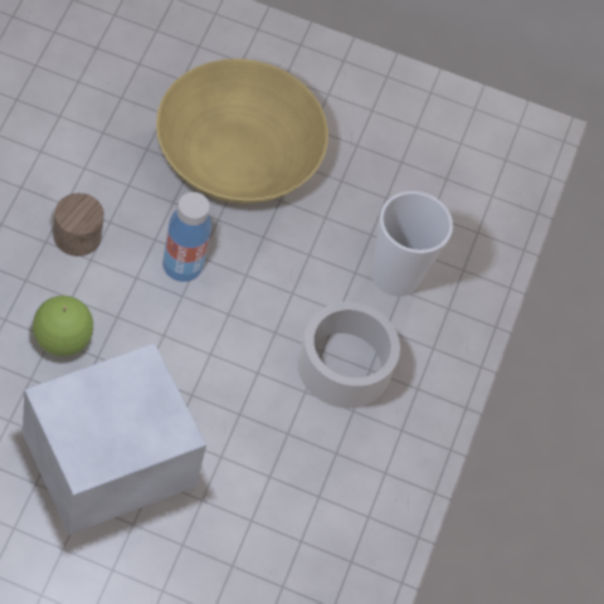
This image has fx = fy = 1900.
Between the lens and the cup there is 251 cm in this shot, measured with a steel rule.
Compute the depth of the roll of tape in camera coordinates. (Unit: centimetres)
That's 248 cm.
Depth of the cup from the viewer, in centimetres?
Depth: 251 cm.
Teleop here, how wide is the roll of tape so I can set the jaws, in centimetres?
12 cm wide.
